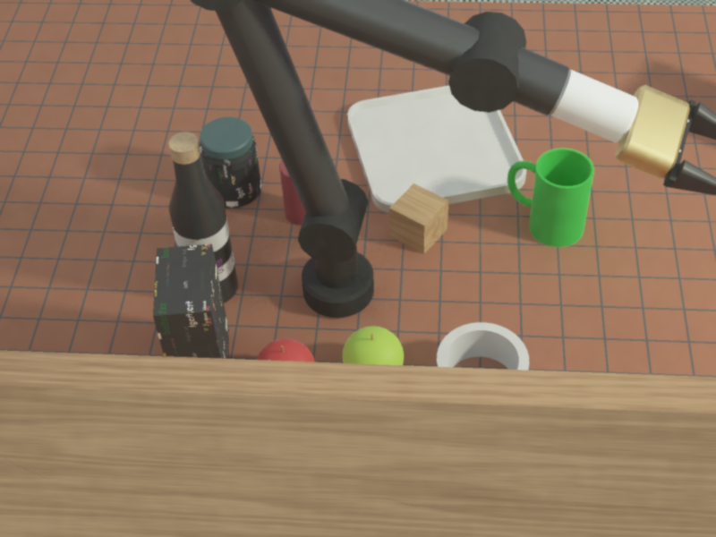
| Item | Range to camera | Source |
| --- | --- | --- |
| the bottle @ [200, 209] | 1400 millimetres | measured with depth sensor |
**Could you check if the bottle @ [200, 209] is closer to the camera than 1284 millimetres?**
no

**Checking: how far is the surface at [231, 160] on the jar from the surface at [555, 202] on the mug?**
about 449 millimetres

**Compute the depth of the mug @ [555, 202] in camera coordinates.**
about 1516 millimetres

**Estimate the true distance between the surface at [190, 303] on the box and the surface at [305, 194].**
about 193 millimetres

